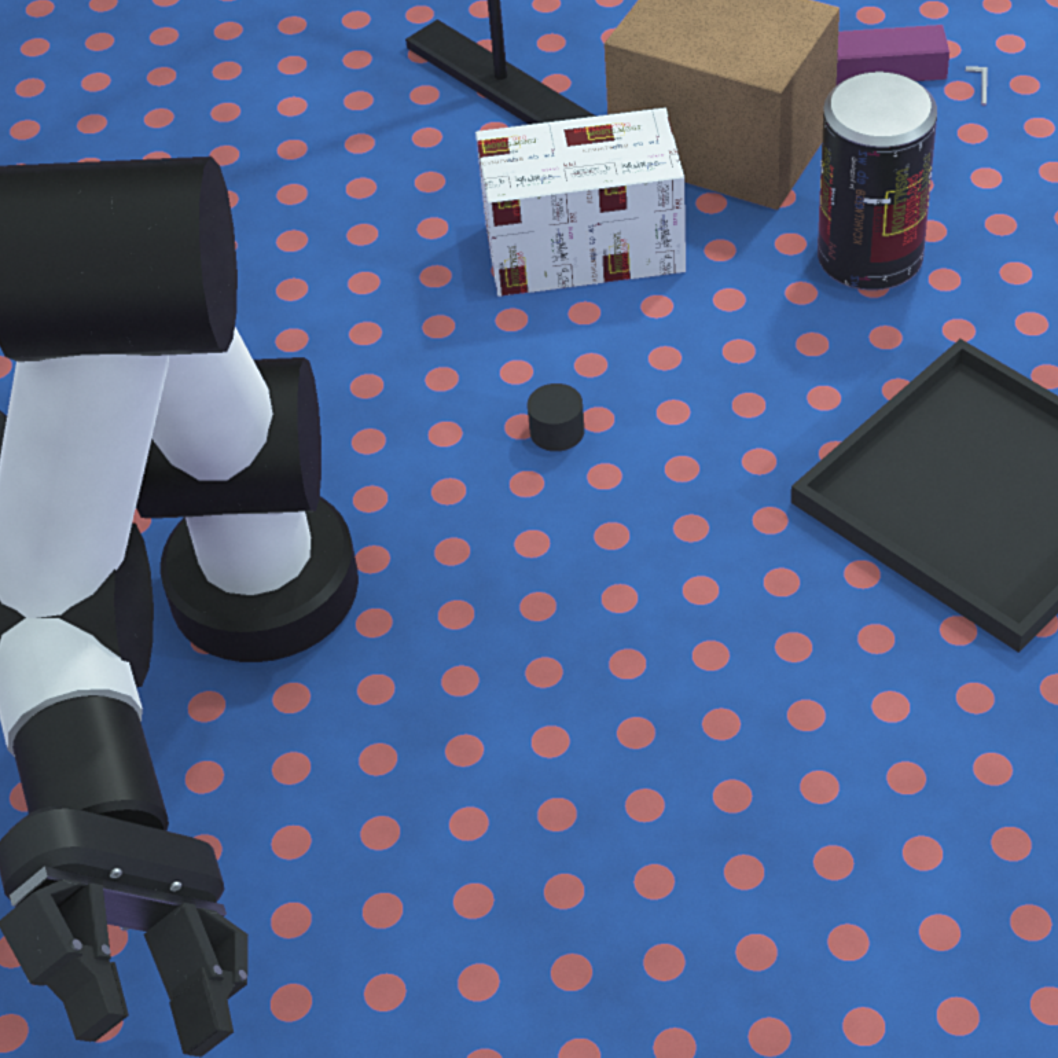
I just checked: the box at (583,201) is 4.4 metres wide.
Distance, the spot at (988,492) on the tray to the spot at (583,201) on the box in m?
Around 0.3 metres.

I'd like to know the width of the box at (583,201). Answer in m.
I think there's been a mix-up: it looks like 0.12 metres, not 4.4 metres.

